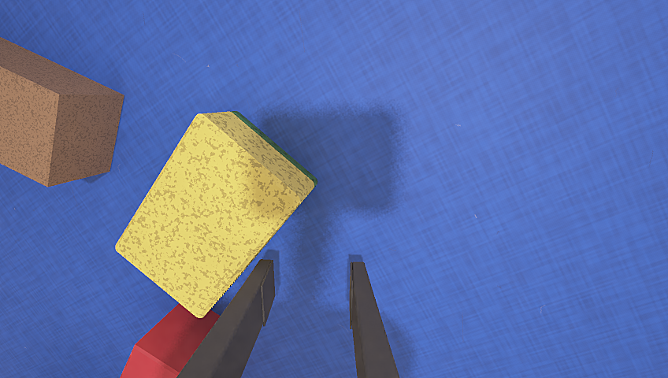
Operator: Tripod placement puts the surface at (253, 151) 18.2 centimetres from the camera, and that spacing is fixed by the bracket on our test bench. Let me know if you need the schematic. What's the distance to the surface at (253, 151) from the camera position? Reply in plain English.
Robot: It's 18.2 centimetres.
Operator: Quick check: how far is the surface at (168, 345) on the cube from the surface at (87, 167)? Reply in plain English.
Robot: It comes to 13.3 centimetres.
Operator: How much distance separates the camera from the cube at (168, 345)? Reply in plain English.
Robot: 22.1 centimetres from the camera.
